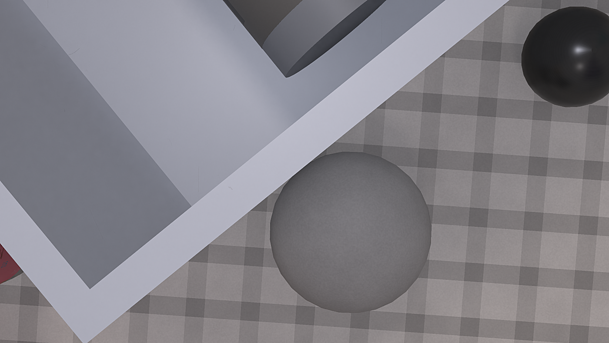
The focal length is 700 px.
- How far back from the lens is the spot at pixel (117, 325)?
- About 32.3 centimeters
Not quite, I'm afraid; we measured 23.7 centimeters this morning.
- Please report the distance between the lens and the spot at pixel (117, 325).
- 23.7 centimeters
